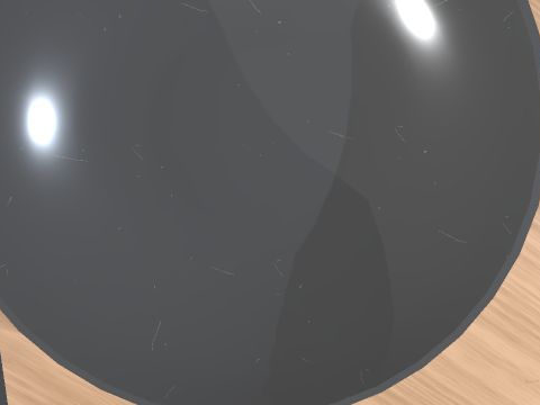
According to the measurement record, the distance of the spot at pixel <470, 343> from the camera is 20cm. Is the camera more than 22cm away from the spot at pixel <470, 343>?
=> No
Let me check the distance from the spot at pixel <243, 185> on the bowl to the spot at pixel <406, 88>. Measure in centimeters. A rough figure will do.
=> 6cm
